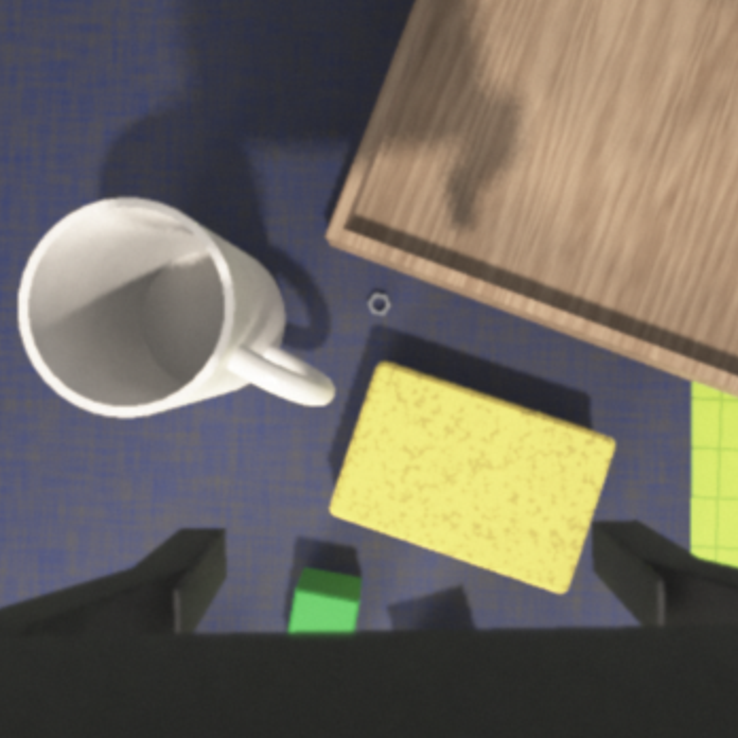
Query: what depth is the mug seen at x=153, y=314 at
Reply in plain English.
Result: Roughly 32.4cm.
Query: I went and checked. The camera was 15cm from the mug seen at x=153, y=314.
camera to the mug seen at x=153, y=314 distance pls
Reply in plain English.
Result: From what you told me, 15cm.
